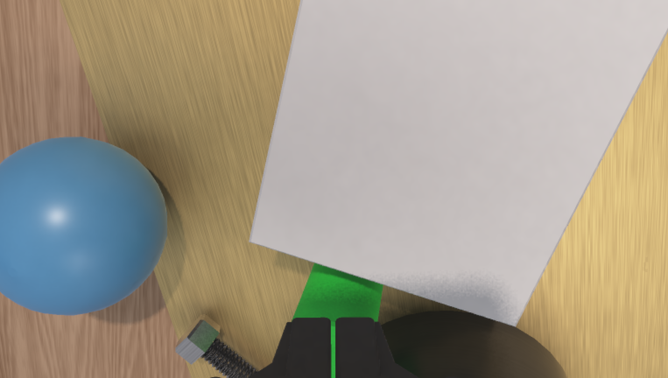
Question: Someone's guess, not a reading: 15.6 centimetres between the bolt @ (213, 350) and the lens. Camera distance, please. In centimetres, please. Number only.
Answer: 24.1

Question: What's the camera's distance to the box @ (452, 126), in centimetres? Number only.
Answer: 14.2

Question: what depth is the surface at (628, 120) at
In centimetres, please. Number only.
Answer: 18.3

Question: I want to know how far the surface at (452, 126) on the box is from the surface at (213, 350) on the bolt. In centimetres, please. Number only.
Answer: 16

